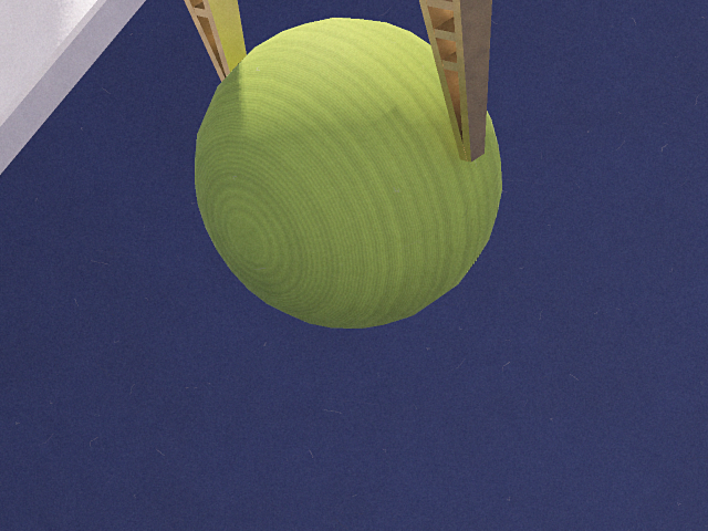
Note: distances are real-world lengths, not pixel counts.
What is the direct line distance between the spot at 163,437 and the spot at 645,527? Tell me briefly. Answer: I'd say 30.4 centimeters.
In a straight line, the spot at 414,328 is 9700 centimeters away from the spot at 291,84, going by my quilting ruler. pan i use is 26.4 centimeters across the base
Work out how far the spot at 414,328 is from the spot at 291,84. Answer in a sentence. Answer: I think there's been a mix-up: it looks like 97 centimeters, not 9700 centimeters.
